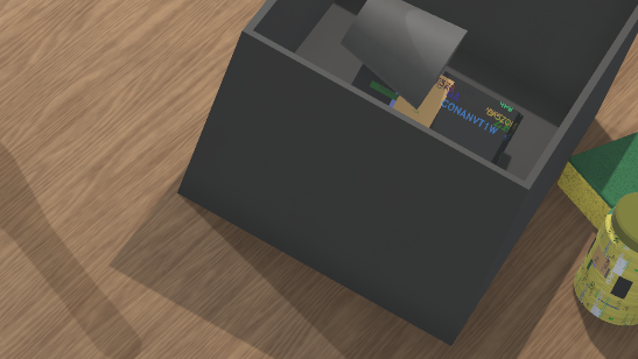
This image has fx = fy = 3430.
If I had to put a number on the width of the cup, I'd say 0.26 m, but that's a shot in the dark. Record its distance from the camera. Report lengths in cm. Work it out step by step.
True size ≈ 9.7 cm
Endpoints: (358, 14), (442, 70)
Apparent size = sqrt((442 - 358)^2 + (70 - 14)^2) = 101 px
Depth = focal length * true size / apparent size = 3430 * 9.7 / 101 = 329.4 cm
